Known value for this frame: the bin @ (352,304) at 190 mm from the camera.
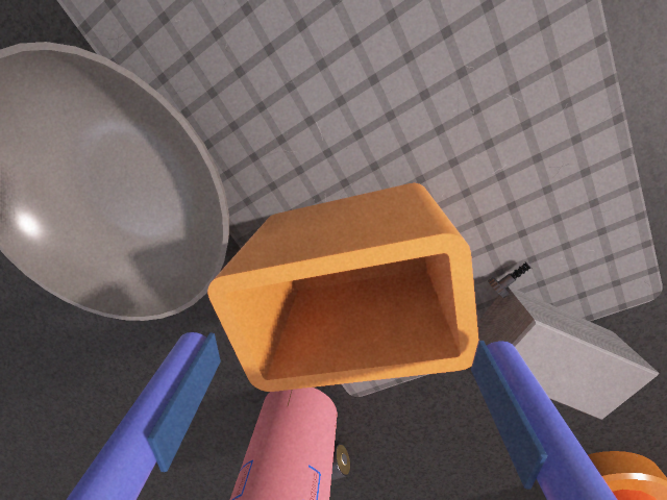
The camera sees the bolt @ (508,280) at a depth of 197 mm.
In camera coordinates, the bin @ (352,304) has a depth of 190 mm.
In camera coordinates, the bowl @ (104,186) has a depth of 203 mm.
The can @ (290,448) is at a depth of 211 mm.
